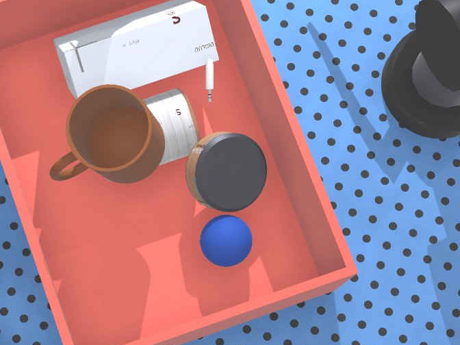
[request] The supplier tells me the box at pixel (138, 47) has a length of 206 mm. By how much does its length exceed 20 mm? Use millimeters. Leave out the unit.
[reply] 186
